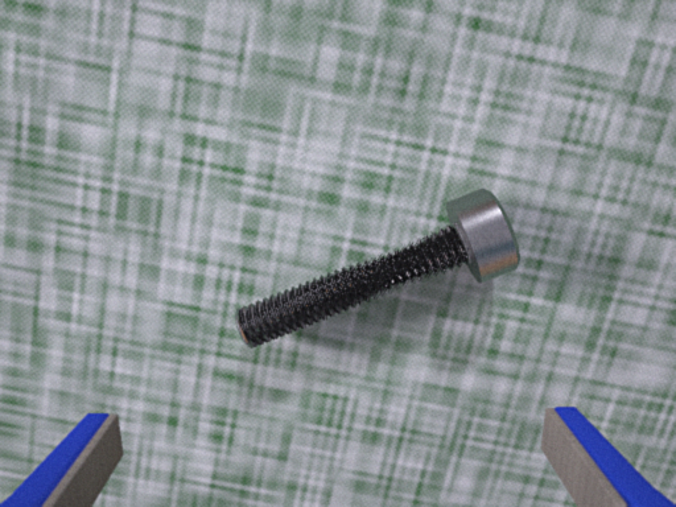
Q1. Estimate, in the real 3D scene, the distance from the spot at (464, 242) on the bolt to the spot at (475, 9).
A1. 10 centimeters.

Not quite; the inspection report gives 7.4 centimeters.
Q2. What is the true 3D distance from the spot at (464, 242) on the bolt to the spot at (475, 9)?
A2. 7.4 centimeters.

